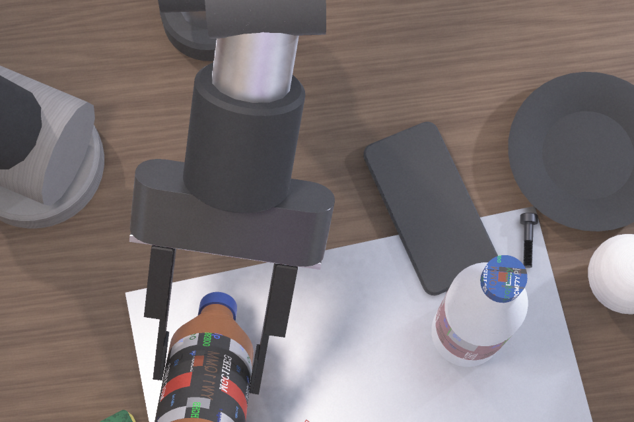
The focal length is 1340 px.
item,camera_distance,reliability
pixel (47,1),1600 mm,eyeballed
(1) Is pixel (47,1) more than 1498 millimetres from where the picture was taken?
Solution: no
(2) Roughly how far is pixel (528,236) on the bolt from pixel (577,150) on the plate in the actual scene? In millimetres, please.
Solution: 92
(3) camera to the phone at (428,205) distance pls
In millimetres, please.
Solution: 1149
